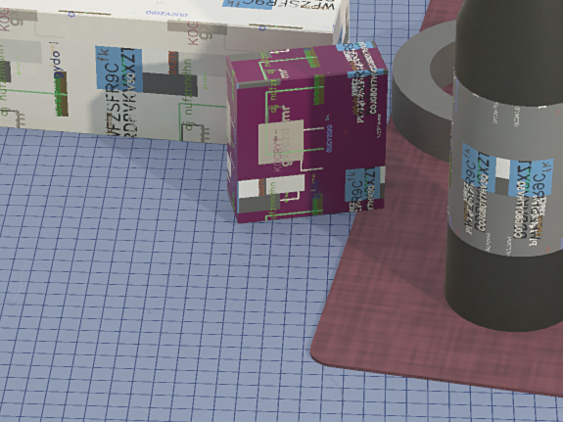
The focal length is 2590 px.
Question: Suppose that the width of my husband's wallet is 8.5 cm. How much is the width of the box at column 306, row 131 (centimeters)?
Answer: 7.3 cm.

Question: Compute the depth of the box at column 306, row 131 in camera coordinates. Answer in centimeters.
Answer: 118.7 cm.

